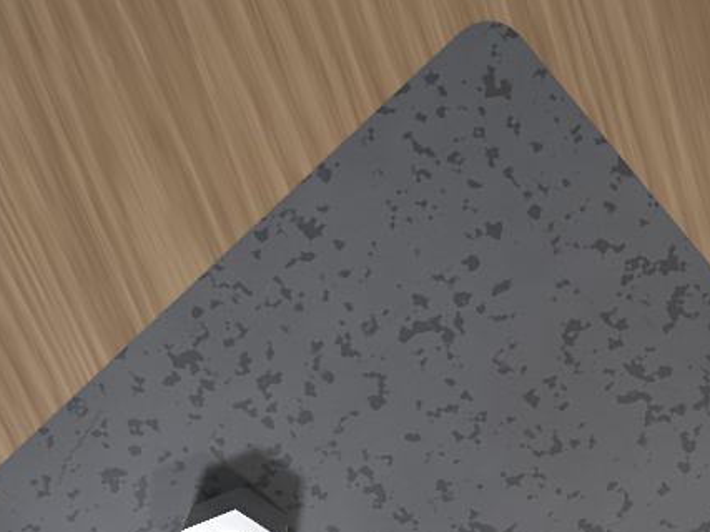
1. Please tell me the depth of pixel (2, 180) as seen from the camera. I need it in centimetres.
21.3
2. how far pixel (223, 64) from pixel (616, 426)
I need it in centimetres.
13.3
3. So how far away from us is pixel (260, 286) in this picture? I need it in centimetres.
21.7
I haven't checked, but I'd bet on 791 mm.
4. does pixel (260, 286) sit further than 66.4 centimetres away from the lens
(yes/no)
No
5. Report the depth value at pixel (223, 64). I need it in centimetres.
20.7
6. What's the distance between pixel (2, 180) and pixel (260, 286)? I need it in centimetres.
6.6
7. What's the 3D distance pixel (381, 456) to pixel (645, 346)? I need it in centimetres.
7.3
